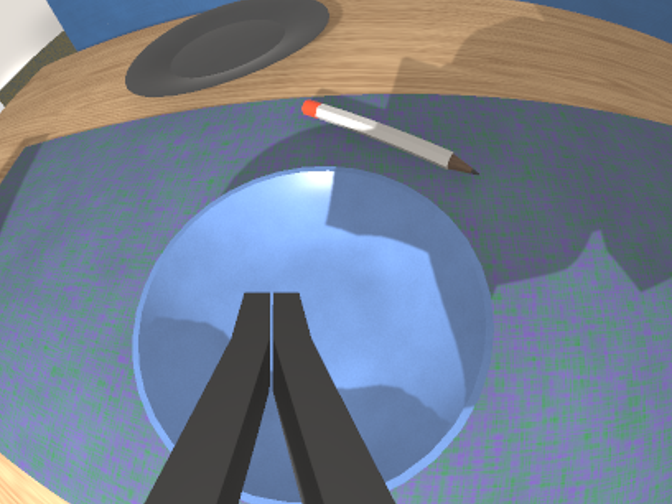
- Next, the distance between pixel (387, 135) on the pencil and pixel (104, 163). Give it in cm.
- roughly 21.3 cm
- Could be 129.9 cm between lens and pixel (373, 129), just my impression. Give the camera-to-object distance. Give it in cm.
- roughly 19.5 cm
